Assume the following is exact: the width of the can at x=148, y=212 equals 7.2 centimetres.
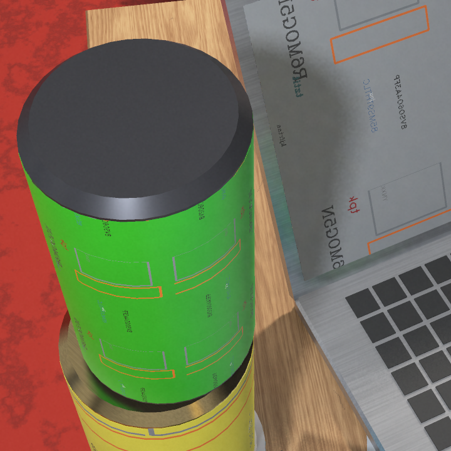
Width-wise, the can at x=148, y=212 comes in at 7.2 centimetres.
